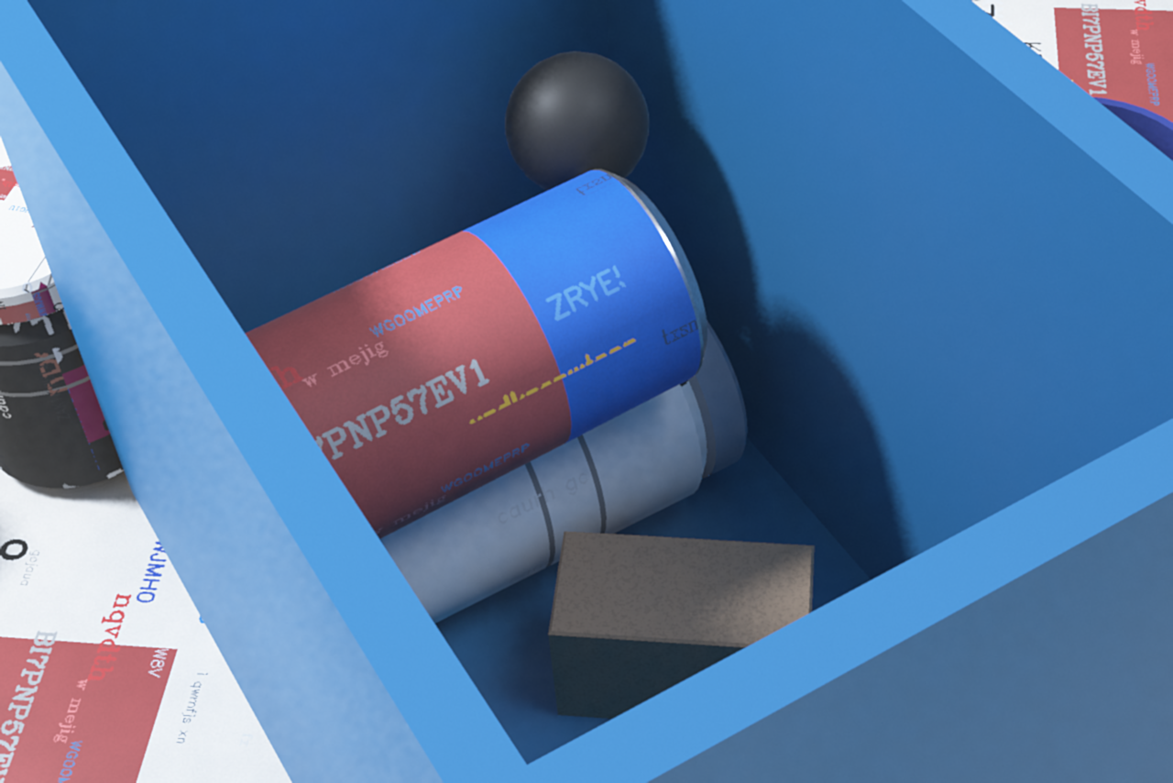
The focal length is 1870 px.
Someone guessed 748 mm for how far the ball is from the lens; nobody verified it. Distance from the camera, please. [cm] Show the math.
True span ≈ 4.2 cm
Opposite edges: (504, 129), (646, 107)
Span in the image = sqrt((646 - 504)^2 + (129 - 107)^2) = 144 px
Distance from the camera = focal length * true span / span in the image = 1870 * 4.2 / 144 = 54.5 cm
